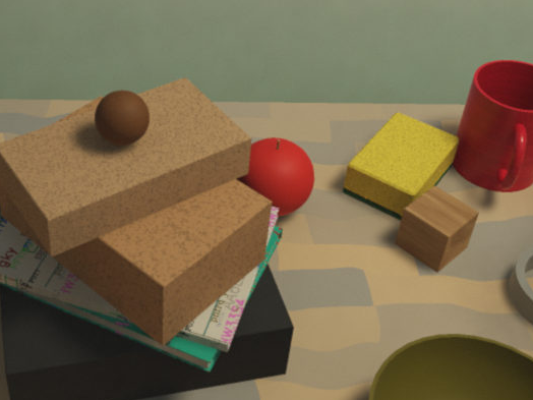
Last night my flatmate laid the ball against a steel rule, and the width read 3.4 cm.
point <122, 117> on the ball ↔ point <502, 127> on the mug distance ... 37 cm
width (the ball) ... 3.4 cm
